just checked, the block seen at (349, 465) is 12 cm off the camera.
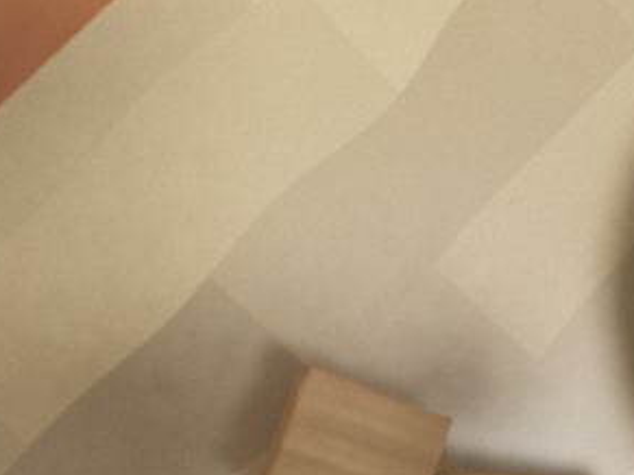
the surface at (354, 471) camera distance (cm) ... 12
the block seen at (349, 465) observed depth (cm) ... 12
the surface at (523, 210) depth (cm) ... 14.8
